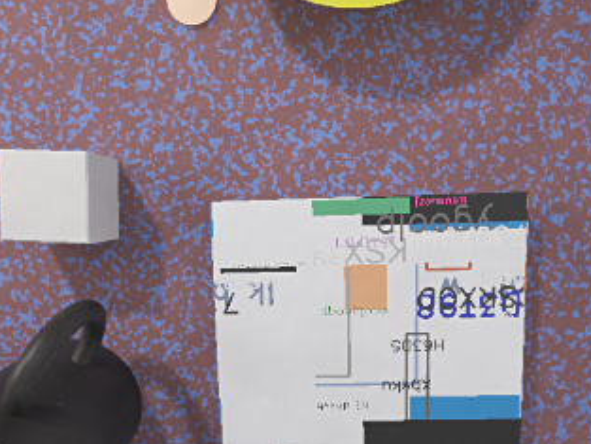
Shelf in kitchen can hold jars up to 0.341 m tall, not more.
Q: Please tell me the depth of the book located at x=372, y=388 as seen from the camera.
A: 0.231 m
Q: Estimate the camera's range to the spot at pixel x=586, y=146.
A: 0.249 m
